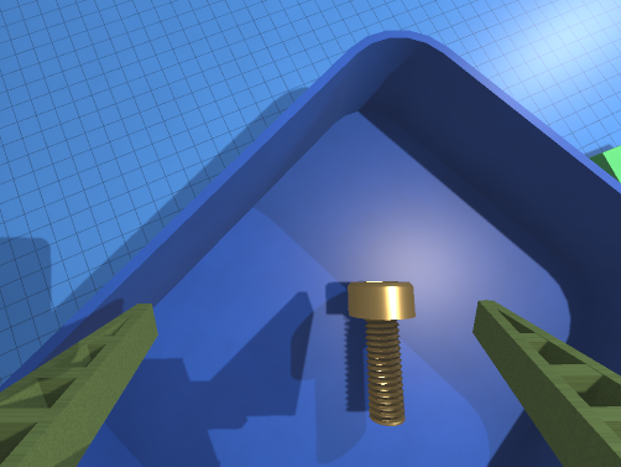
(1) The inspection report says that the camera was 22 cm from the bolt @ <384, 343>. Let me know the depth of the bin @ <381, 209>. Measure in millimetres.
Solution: 263 mm
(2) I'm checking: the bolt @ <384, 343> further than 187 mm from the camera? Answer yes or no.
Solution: yes
